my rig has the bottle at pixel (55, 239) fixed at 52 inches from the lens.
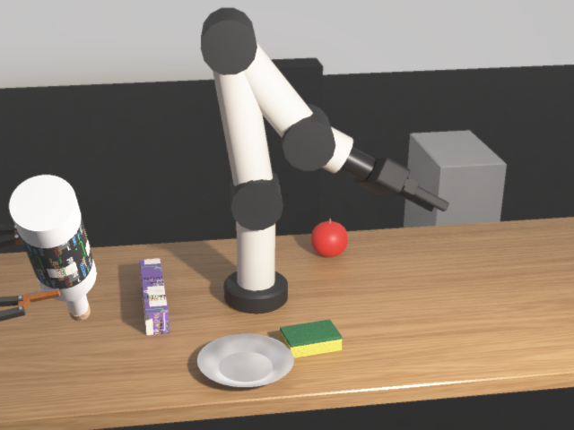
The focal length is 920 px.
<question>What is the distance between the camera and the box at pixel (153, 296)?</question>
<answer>76.7 inches.</answer>
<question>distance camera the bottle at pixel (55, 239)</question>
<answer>Using the given value, 52 inches.</answer>
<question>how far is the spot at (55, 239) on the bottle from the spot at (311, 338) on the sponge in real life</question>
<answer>It comes to 26.8 inches.</answer>
